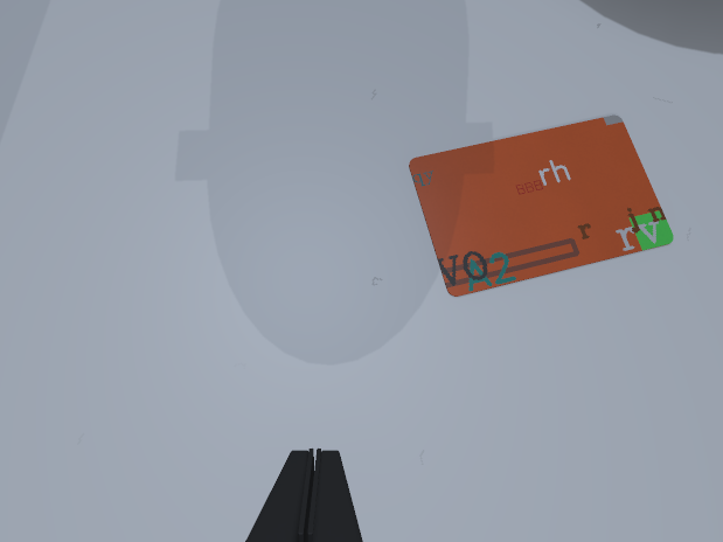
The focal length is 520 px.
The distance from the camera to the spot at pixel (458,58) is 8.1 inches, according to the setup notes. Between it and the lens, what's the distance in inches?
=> 8.1
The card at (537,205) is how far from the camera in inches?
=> 7.4
